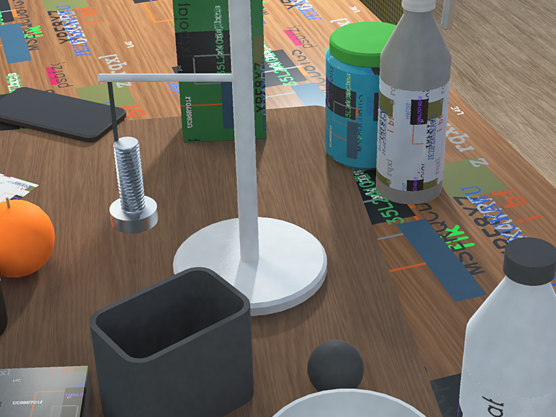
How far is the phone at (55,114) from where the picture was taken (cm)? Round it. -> 120
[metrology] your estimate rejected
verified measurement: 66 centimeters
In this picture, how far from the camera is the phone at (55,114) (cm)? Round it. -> 66
